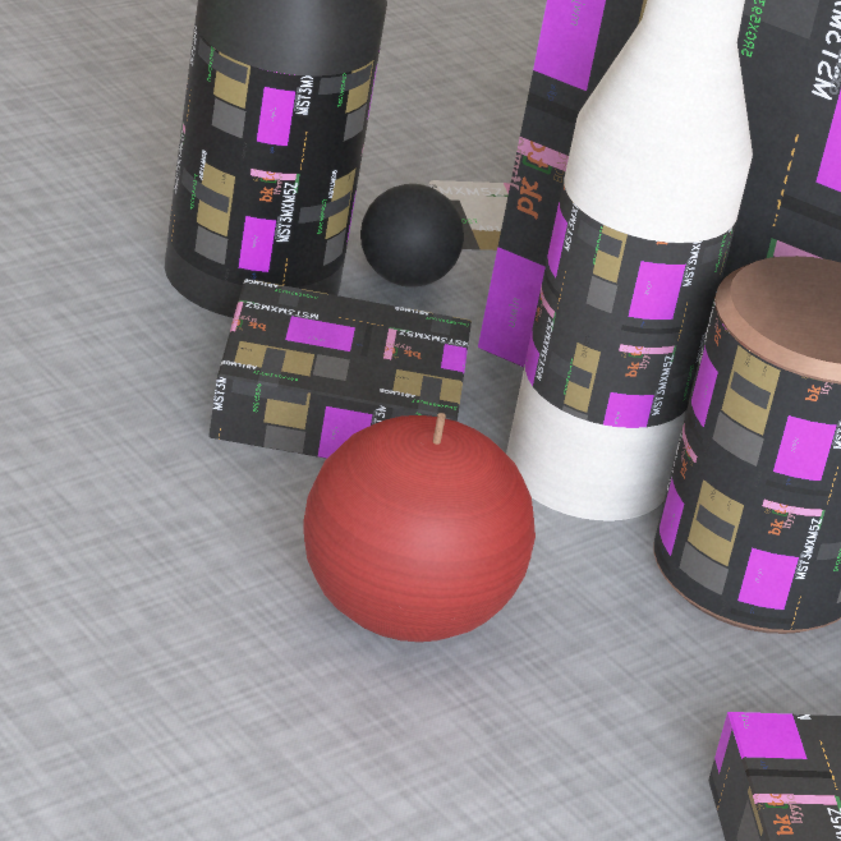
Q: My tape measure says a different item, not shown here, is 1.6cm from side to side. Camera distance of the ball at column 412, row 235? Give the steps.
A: Actual size ≈ 3.9 cm
Edges: (376, 199), (448, 271)
Size in pixels = √((448 − 376)² + (271 − 199)²) = 102 px
Focal length ≈ 2810 px
Depth = focal length × actual size / size in pixels = 2810 × 3.9 / 102 = 107.4 cm
